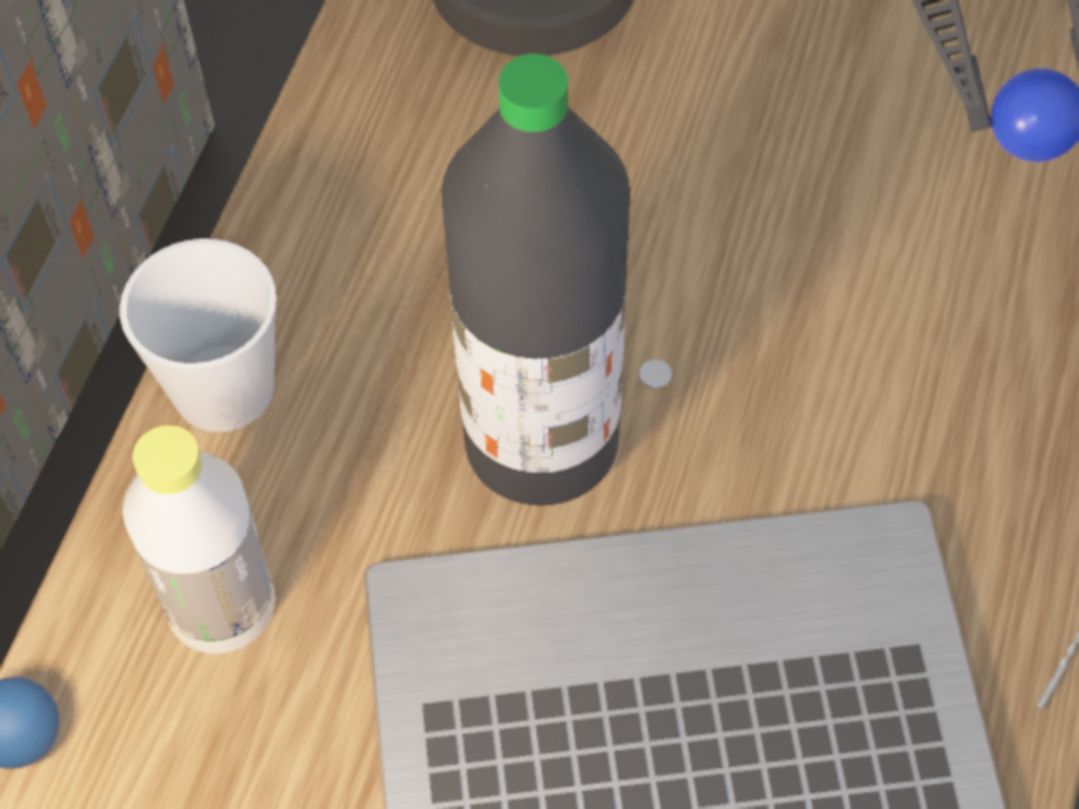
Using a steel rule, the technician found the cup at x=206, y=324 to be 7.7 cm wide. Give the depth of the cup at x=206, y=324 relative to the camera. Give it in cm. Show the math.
Physical span = 7.7 cm (as stated)
Opposite edges: (127, 335), (273, 335)
Span in the image = 273 − 127 = 146 px
Focal length ≈ 1930 px
Depth = focal length × physical span / span in the image = 1930 × 7.7 / 146 = 101.8 cm
